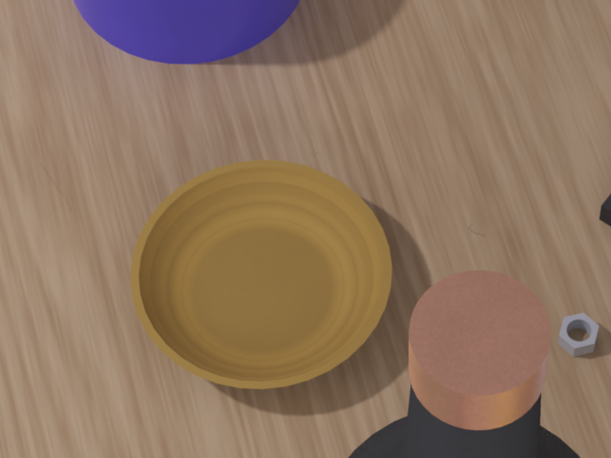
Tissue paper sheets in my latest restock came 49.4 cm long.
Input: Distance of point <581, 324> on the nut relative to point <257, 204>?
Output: 12.6 cm
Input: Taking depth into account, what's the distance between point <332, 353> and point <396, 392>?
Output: 2.7 cm
